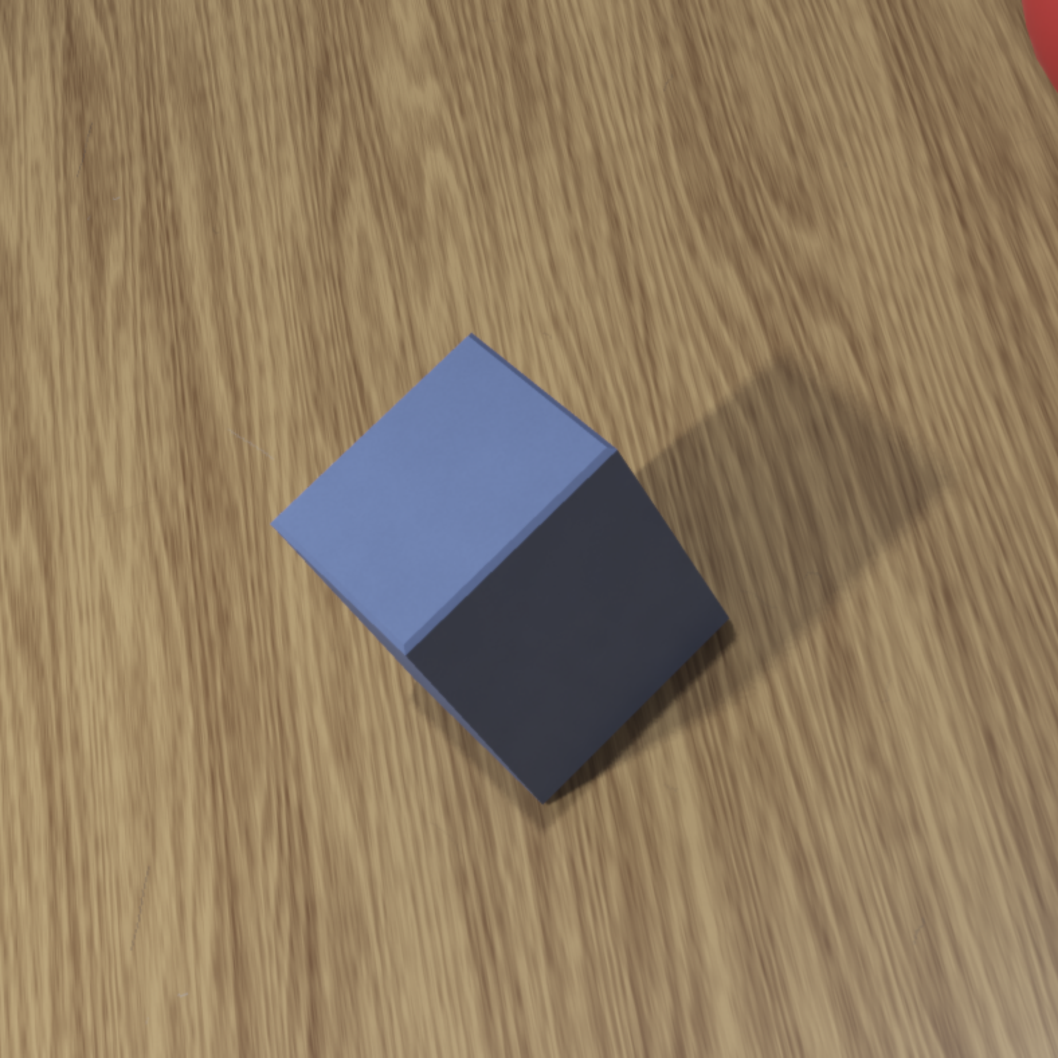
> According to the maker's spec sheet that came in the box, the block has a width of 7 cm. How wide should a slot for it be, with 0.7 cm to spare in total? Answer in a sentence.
That comes to 7.7 cm.
